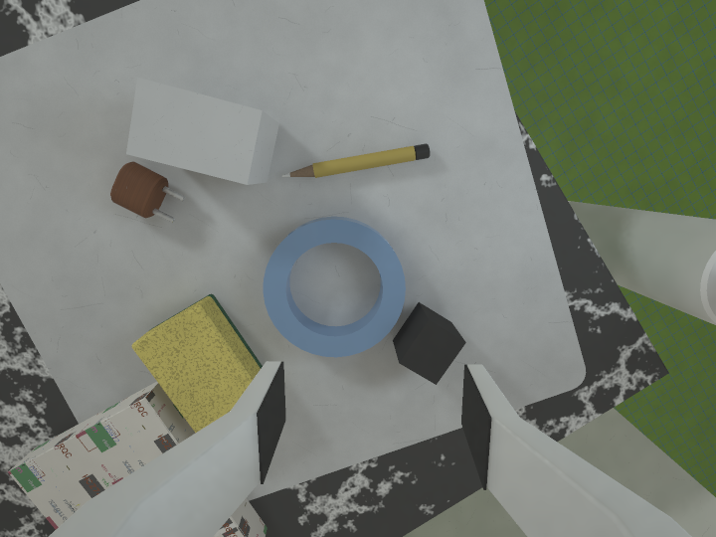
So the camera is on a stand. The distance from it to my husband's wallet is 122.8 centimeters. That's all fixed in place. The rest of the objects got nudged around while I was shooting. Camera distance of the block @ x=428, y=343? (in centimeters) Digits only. 33.8
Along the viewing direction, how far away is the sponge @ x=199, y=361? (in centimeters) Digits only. 34.9
